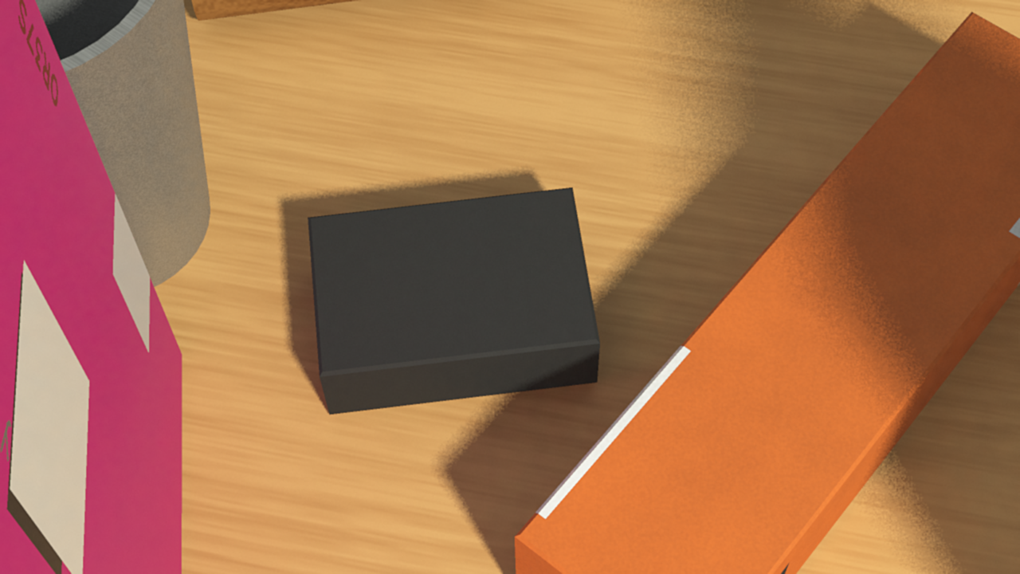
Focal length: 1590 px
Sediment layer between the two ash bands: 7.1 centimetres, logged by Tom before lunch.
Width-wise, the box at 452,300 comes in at 6.3 centimetres.
